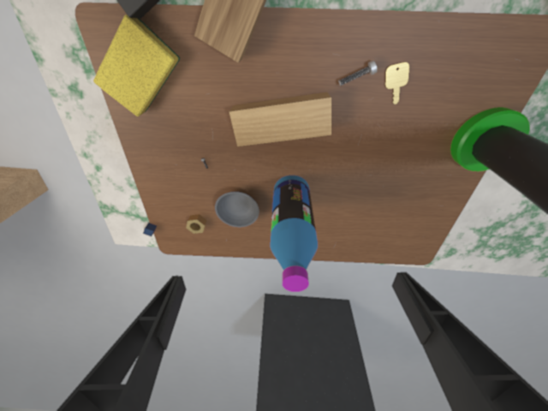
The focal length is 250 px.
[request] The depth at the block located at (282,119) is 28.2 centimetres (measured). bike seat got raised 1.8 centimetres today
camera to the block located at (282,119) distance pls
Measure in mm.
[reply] 282 millimeters
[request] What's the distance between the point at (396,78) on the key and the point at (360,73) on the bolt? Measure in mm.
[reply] 44 millimeters
